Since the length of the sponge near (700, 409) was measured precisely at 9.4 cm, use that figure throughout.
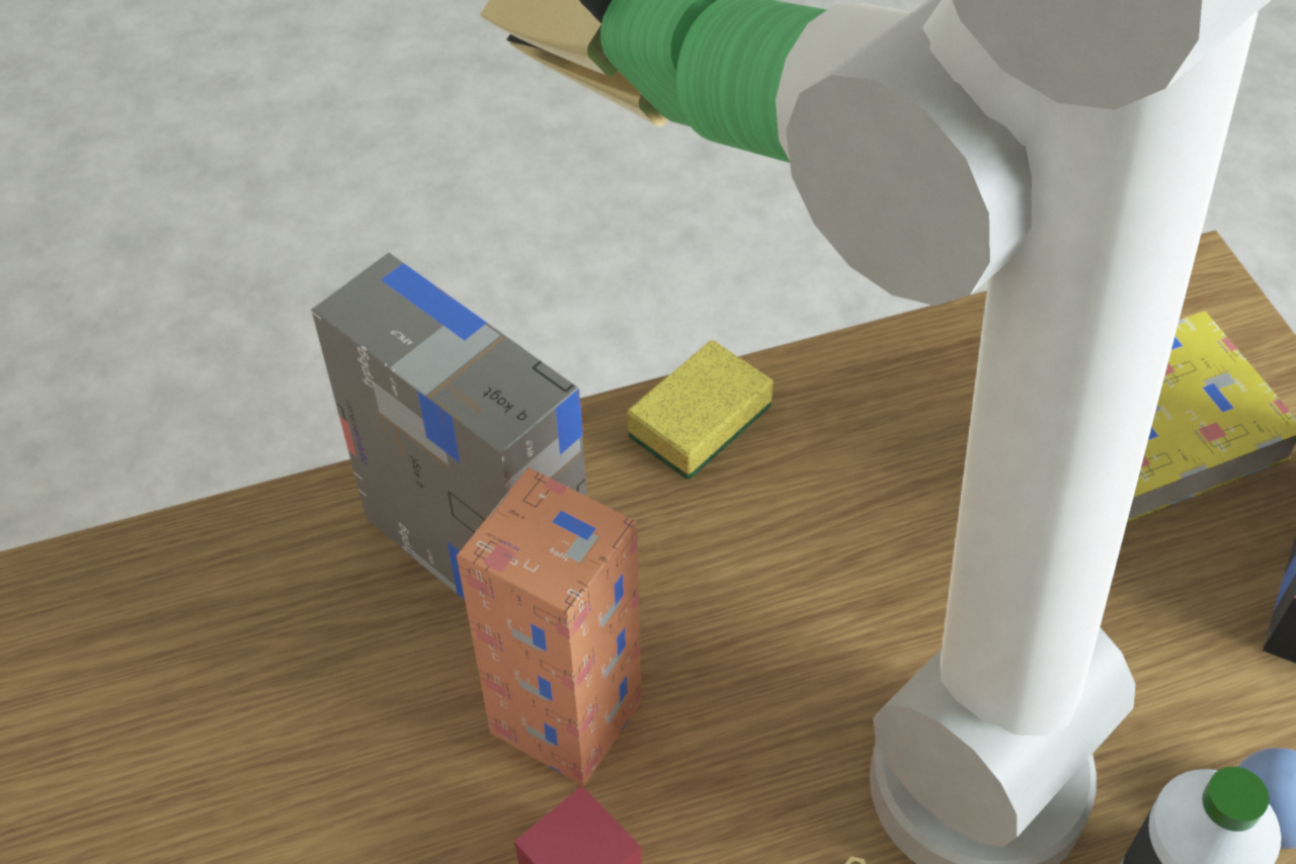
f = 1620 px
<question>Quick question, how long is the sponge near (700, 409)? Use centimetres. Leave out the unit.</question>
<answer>9.4</answer>
